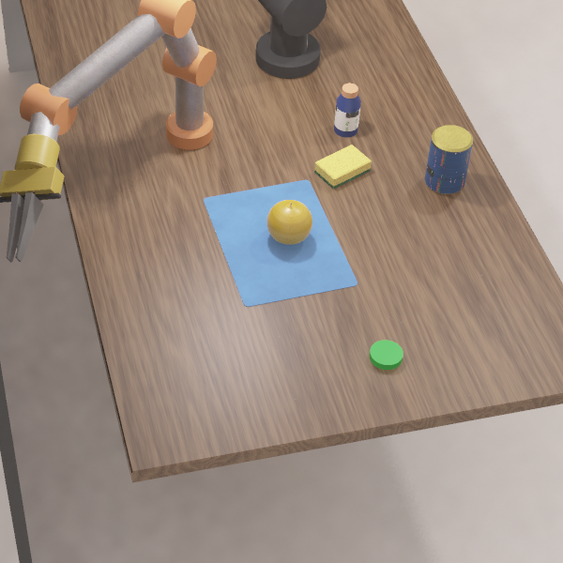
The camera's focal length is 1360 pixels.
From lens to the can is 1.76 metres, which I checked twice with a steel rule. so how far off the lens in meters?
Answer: The distance between the lens and the can is 1.76 metres.
